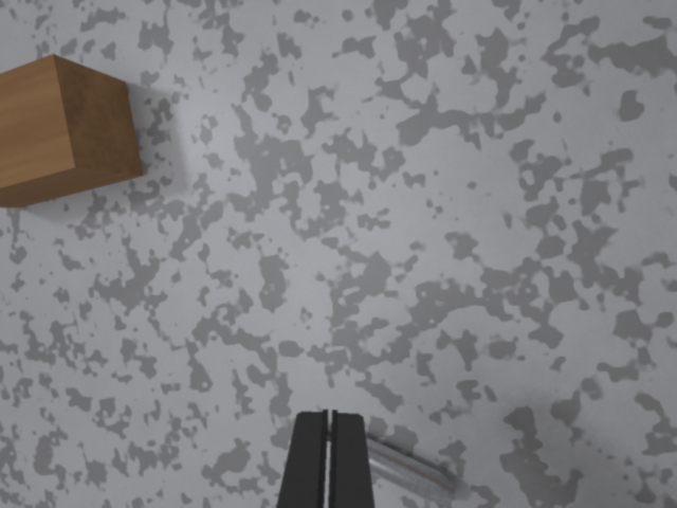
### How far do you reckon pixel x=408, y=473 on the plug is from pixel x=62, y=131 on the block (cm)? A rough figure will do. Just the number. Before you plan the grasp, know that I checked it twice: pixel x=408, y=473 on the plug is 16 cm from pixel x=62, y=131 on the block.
16

